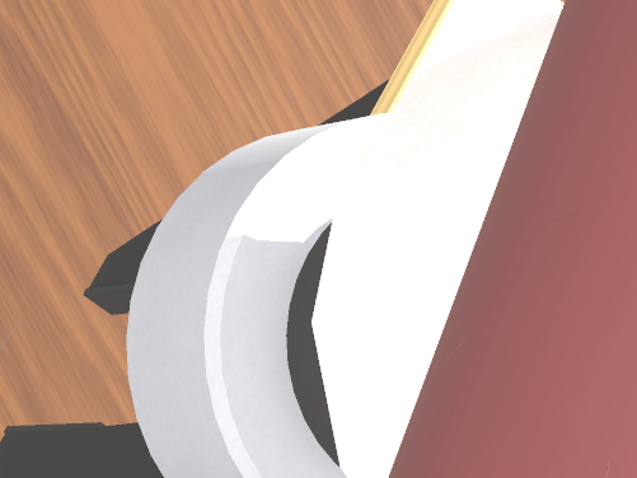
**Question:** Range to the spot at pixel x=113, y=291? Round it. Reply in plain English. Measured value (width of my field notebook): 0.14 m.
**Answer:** Its depth is about 0.55 m.

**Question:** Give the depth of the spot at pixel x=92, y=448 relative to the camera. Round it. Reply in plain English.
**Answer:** About 0.51 m from the camera.

